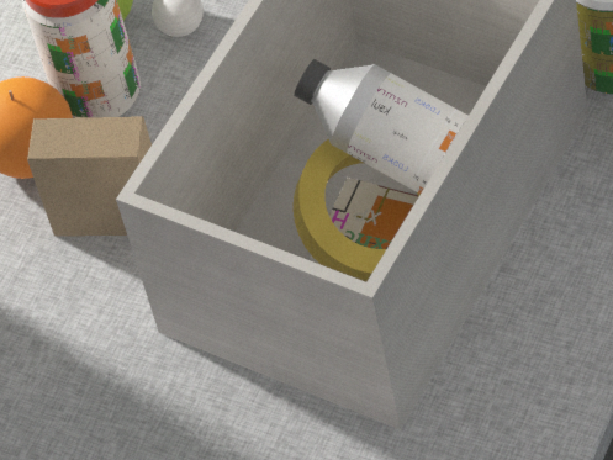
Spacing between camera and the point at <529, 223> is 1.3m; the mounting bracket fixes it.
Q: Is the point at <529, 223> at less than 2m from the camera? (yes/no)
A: yes
